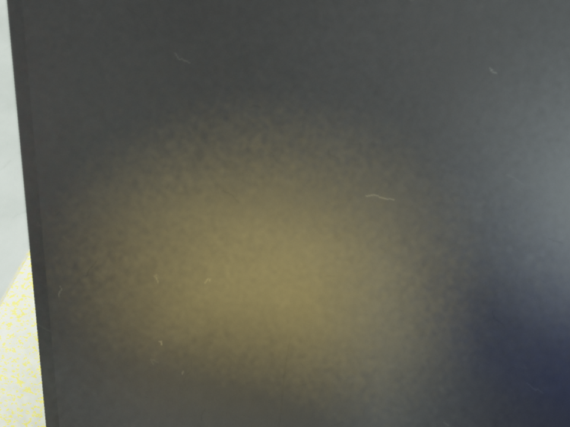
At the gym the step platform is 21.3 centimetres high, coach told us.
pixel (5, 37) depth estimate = 253.5 centimetres
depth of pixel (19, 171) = 238.7 centimetres
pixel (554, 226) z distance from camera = 48.7 centimetres
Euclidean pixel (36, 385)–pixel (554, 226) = 38 centimetres
